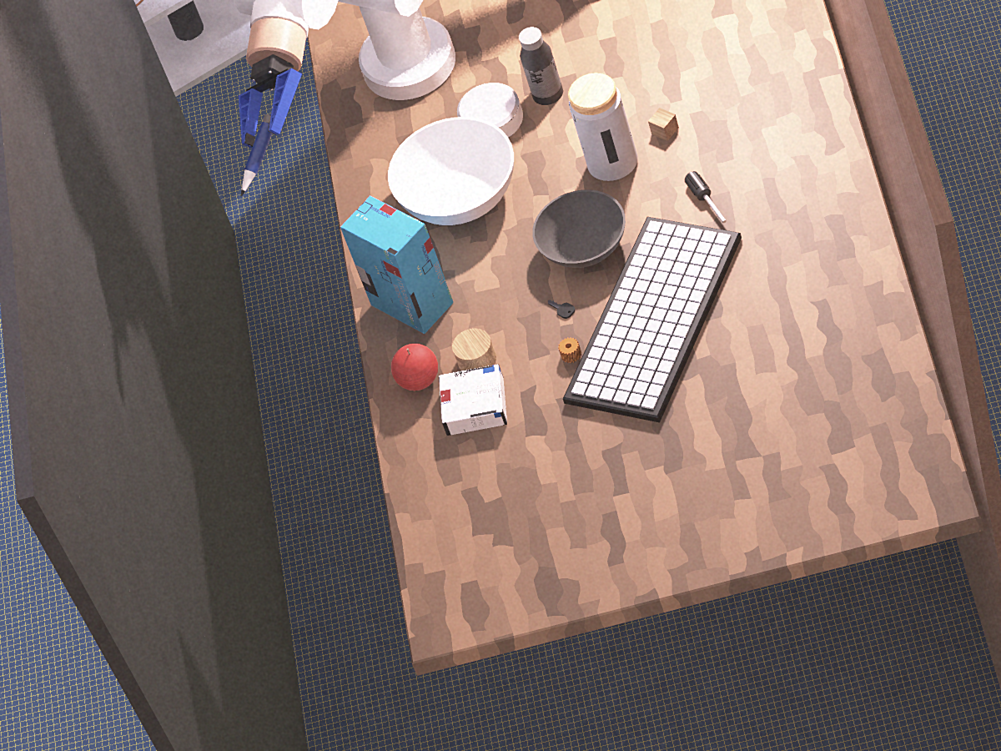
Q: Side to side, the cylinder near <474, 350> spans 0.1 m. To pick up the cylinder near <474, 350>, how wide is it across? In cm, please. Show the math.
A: Real size ≈ 10.0 cm (from the question)
There's nothing to calculate: the width is 10.0 cm.
